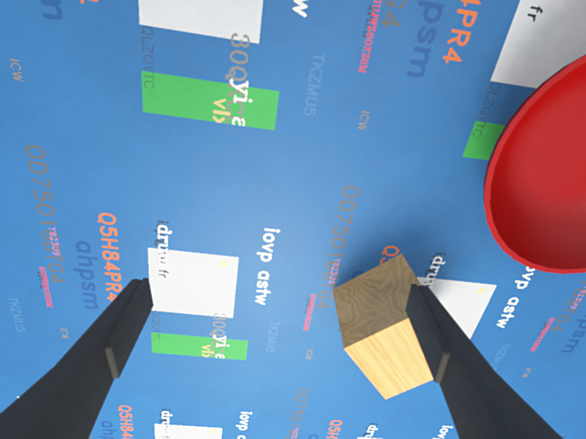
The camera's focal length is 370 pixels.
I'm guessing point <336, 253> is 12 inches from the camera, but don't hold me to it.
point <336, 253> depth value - 9.4 inches.
